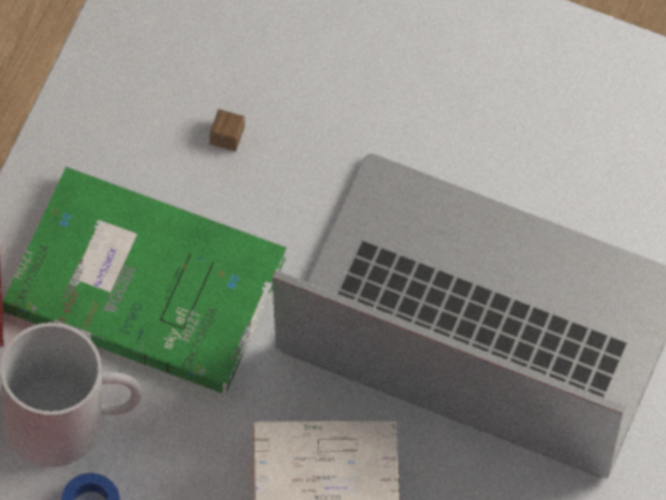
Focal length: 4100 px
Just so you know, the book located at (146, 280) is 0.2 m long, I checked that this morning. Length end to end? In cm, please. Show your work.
Real size = 20.0 cm (your figure)
There's nothing to calculate: the length is 20.0 cm.
